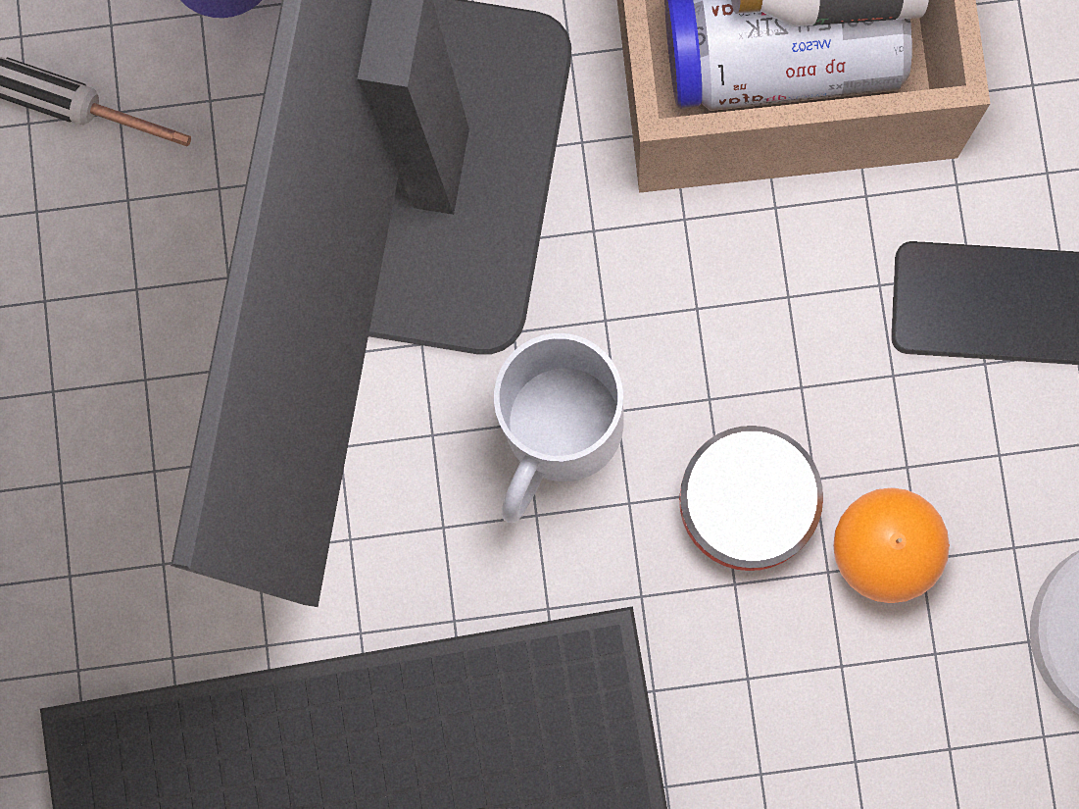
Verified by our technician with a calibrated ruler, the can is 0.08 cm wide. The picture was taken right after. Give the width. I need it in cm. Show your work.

0.08 cm can't be right, so I'll go by the picture.
Distance from the camera ≈ 123.3 cm
Edge pixels: (687, 466), (814, 529)
Apparent span = √((814 - 687)² + (529 - 466)²) = 142 px
Focal length ≈ 2080 px
True span = distance from the camera × apparent span / focal length = 123.3 × 142 / 2080 = 8.4 cm
